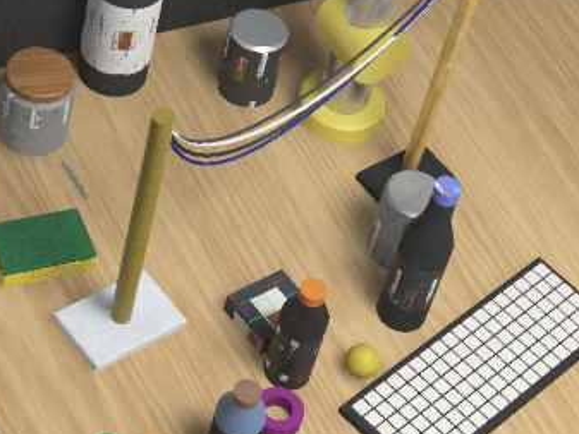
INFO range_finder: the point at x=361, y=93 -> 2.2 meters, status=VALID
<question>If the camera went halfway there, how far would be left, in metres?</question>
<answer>1.1</answer>
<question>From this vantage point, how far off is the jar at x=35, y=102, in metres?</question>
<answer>2.07</answer>
